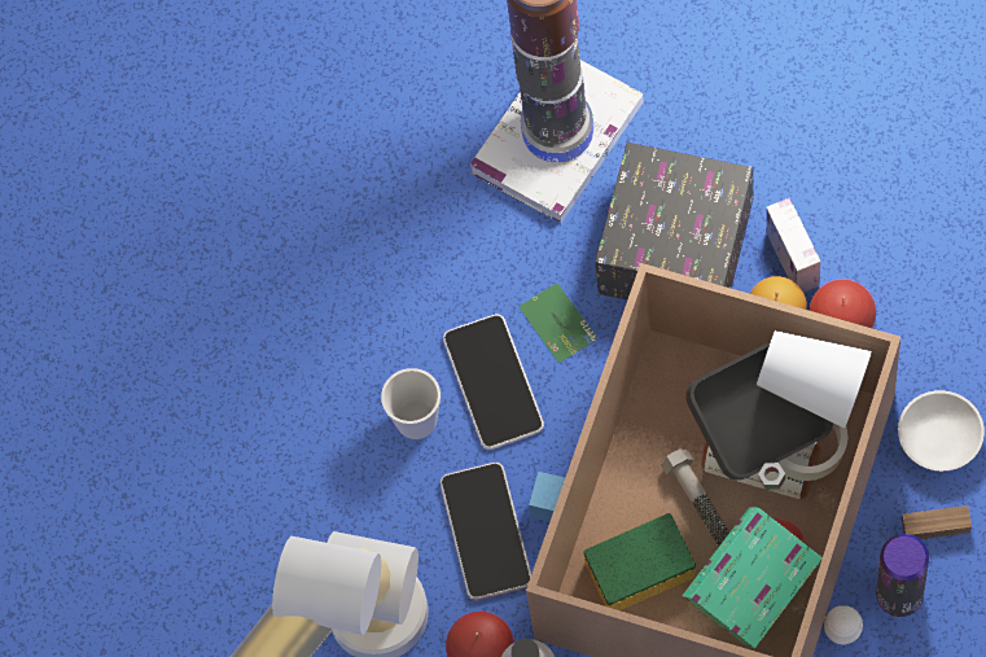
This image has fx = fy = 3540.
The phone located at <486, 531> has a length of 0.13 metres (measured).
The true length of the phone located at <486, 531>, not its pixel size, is 0.13 metres.
